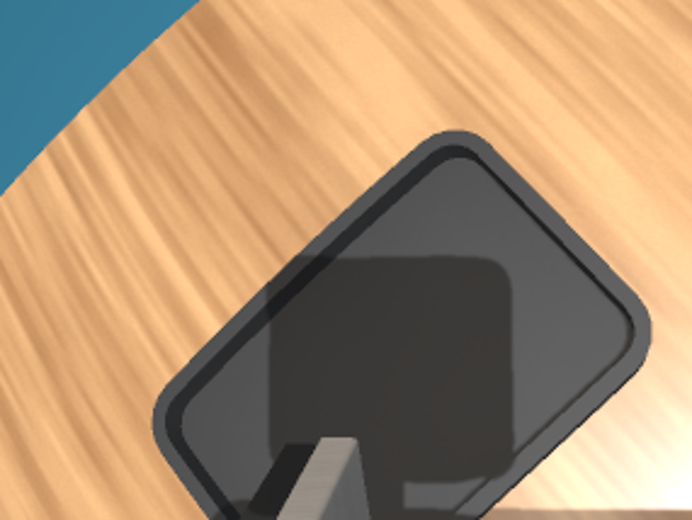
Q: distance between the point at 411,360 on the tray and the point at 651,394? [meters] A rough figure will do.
0.05 metres

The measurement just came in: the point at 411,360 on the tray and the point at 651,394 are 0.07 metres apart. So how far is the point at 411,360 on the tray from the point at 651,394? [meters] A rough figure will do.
0.07 metres

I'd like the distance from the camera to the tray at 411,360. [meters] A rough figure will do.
0.23 metres

